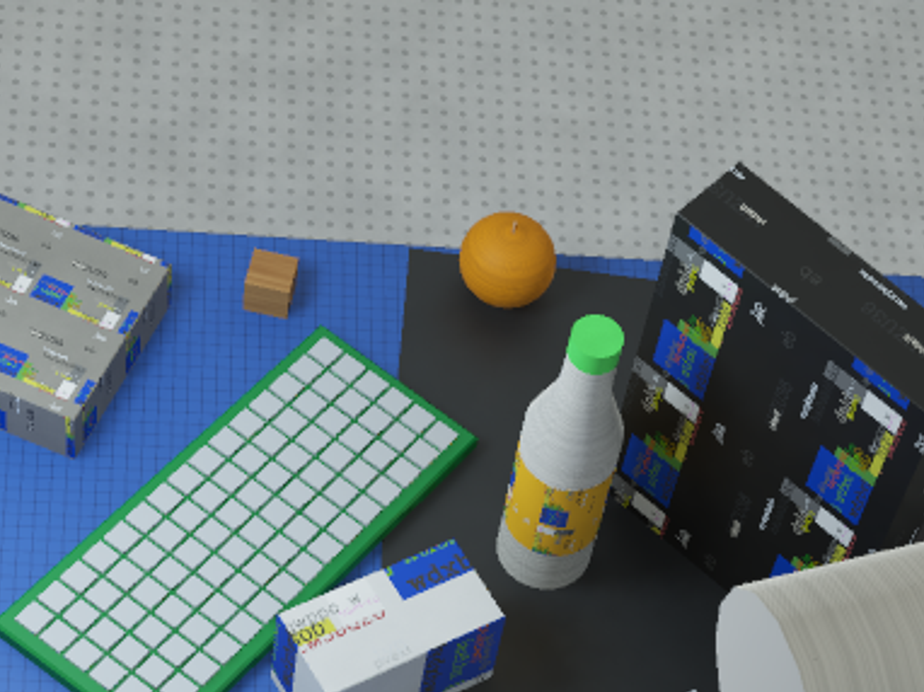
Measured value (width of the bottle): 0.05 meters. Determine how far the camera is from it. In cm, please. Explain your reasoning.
Real size ≈ 5.0 cm (your figure)
Edges: (522, 440), (616, 463)
Size in pixels = √((616 - 522)² + (463 - 440)²) = 97 px
Focal length ≈ 2810 px
Distance = focal length · real size / size in pixels = 2810 · 5.0 / 97 = 144.8 cm
